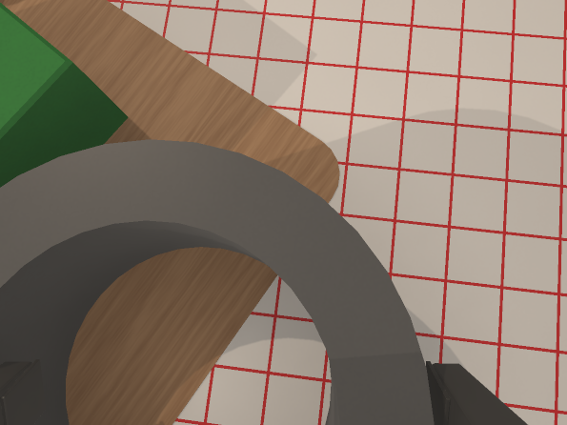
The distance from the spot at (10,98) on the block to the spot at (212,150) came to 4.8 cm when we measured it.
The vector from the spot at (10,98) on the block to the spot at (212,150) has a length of 4.8 cm.
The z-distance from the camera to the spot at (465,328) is 12.1 cm.
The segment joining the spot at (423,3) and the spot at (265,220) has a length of 9 cm.
